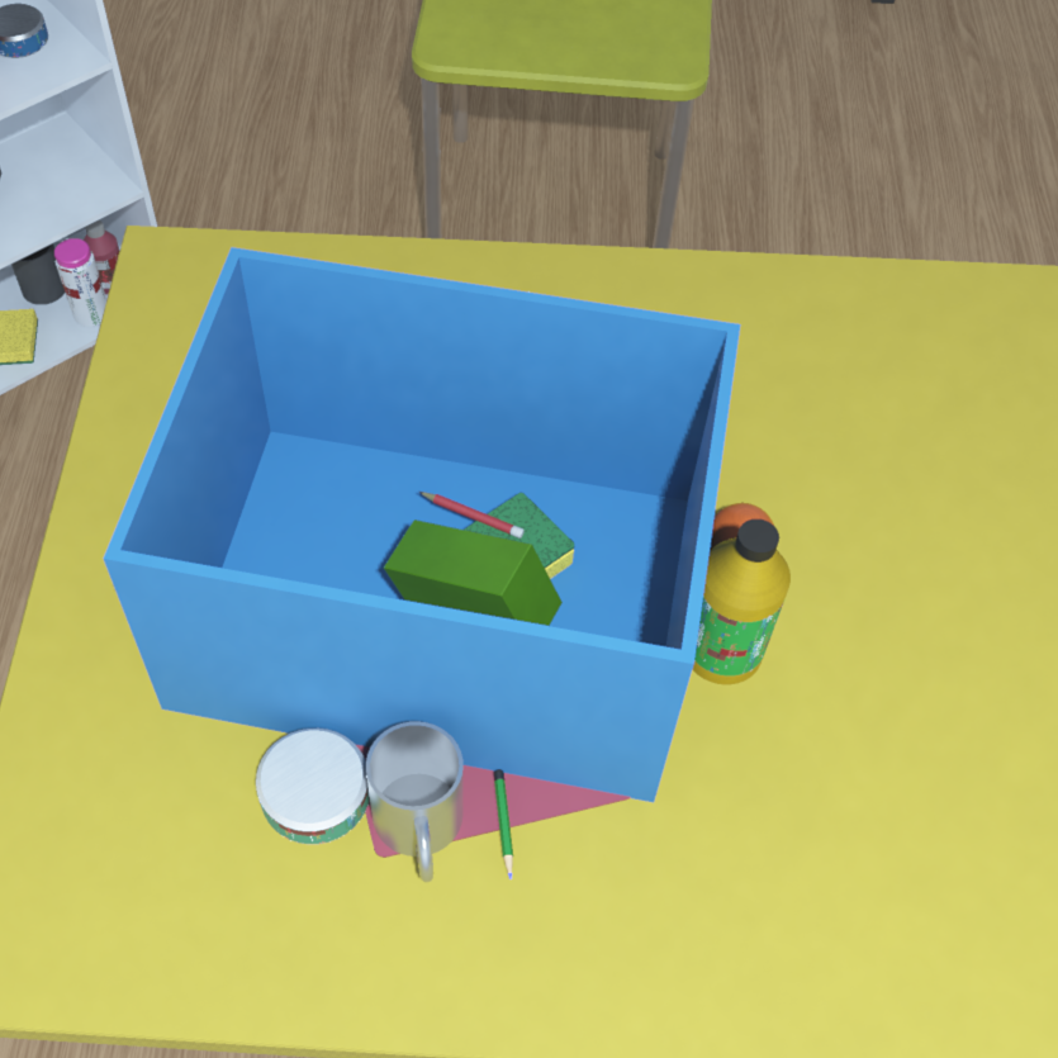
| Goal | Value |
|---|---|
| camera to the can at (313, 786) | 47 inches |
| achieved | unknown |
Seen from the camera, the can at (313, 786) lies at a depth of 41.7 inches.
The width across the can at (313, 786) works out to 3.2 inches.
